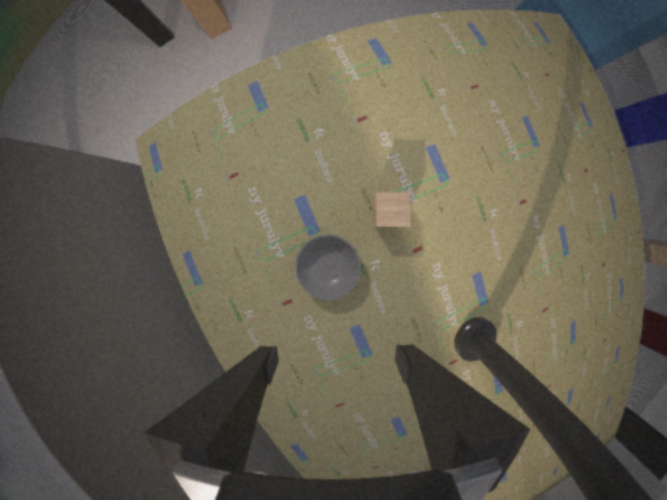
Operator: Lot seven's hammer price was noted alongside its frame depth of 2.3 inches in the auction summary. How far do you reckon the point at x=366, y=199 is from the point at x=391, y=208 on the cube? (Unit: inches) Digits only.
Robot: 2.5
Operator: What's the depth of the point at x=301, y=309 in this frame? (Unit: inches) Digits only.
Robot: 17.9
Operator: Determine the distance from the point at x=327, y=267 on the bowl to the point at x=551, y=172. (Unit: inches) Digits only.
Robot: 19.9
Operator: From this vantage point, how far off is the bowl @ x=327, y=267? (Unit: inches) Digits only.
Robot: 17.4
